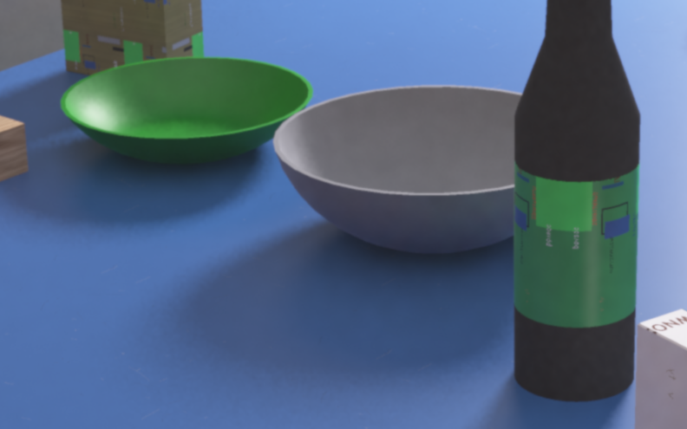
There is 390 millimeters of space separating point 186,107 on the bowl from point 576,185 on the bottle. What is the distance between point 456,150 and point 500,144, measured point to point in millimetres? 22 millimeters
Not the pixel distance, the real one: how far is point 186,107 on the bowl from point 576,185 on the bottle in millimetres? 390 millimeters
